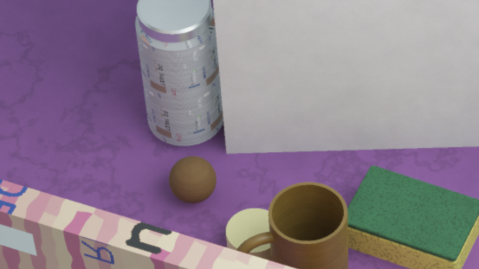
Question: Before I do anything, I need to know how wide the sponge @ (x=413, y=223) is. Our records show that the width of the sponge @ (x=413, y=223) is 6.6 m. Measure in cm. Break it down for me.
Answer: 6.6 m can't be right, so I'll go by the picture.
Distance from the camera ≈ 182.2 cm
Edge pixels: (399, 264), (426, 182)
Size in pixels = sqrt((426 - 399)^2 + (264 - 182)^2) = 86 px
Focal length ≈ 2080 px
True size = distance from the camera * size in pixels / focal length = 182.2 * 86 / 2080 = 7.5 cm
